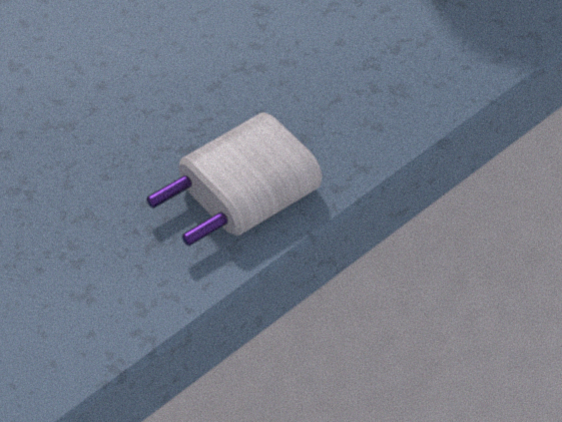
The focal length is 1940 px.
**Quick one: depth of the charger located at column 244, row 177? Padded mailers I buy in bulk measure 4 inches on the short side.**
23.7 inches

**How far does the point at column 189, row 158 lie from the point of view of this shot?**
23.9 inches

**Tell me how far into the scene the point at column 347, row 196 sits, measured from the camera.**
24.3 inches

